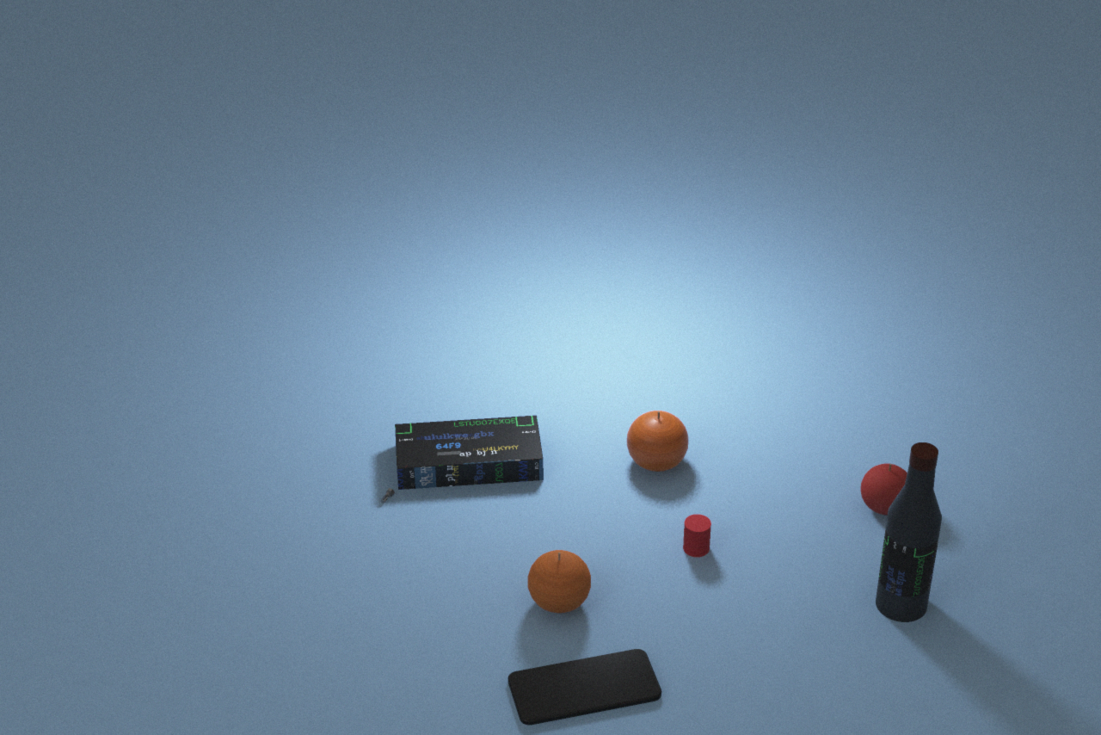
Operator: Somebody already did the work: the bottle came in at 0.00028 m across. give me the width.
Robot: I think there's been a mix-up: it looks like 0.06 m, not 0.00028 m.
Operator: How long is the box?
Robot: 0.18 m.
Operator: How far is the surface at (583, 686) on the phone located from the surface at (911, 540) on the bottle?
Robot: 0.4 m.
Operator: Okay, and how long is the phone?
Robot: 0.16 m.
